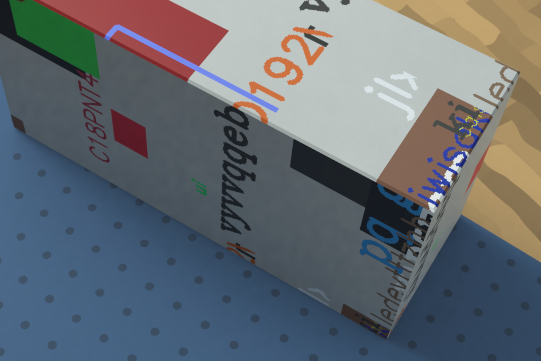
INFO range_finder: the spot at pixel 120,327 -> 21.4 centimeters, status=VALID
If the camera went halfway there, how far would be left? 10.7 centimeters
